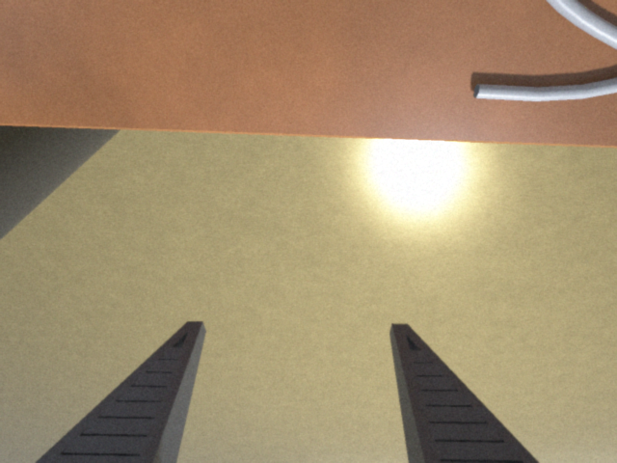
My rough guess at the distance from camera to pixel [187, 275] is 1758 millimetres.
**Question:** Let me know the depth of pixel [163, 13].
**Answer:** 150 millimetres.

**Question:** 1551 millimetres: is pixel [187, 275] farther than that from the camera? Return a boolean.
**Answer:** false

